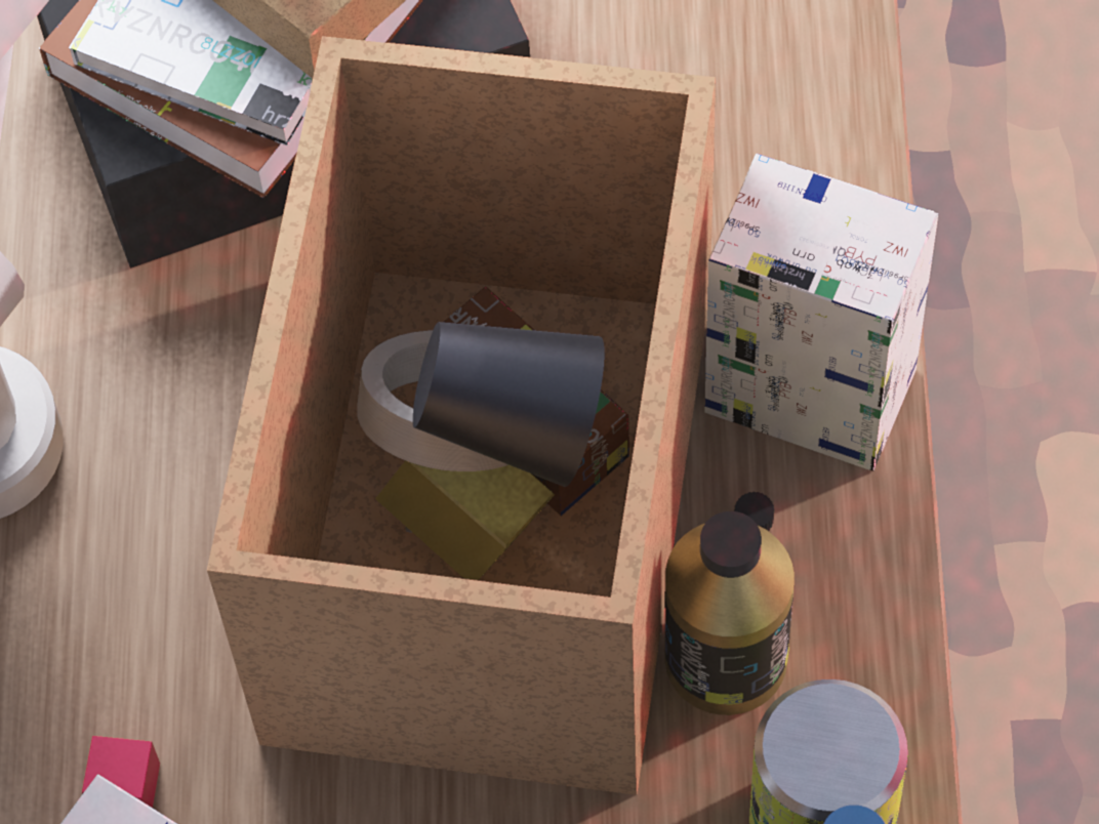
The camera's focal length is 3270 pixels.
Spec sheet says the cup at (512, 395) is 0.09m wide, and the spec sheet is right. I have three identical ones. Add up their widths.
0.27m.
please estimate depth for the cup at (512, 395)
1.6m.
